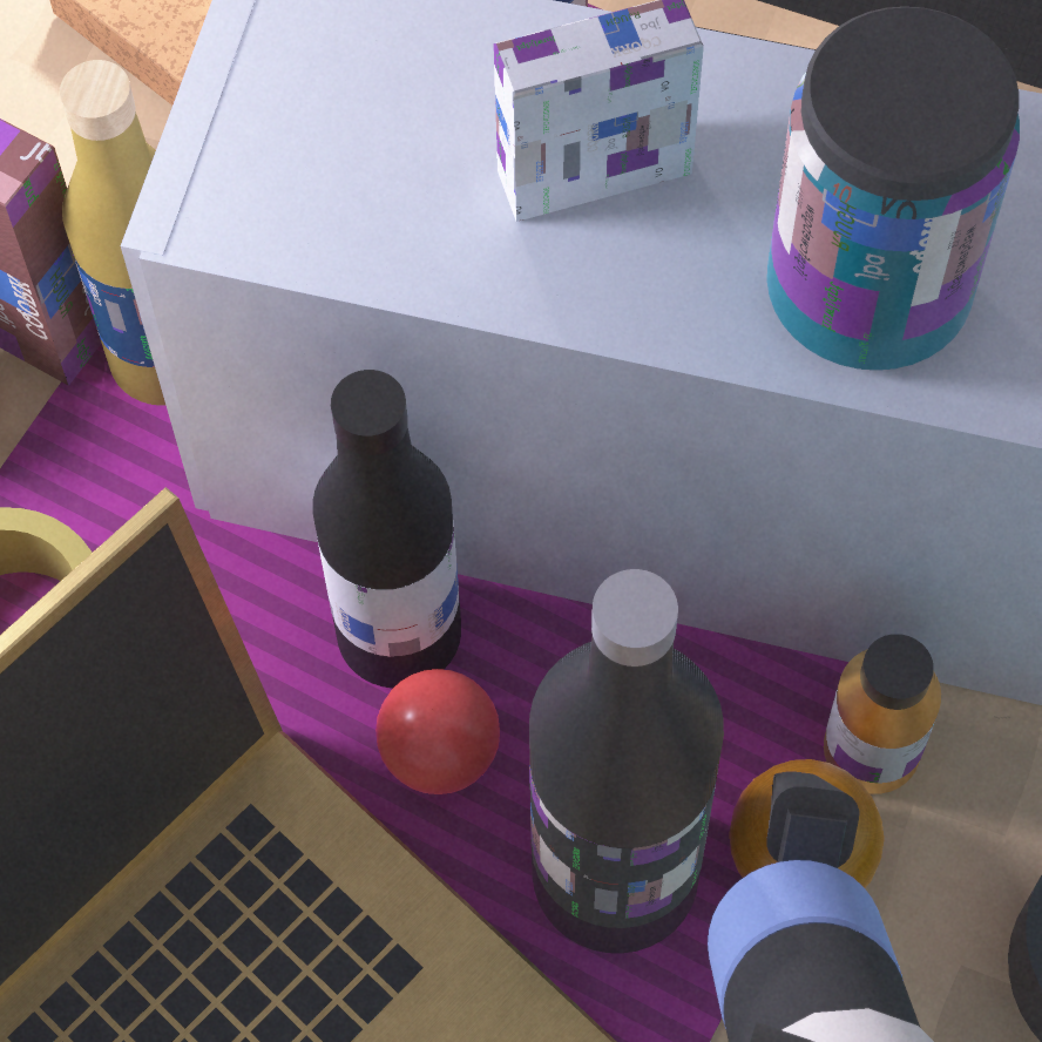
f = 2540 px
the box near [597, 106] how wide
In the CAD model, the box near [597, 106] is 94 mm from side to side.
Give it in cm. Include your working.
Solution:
True span = 9.4 cm (your figure)
There's nothing to calculate: the width is 9.4 cm.
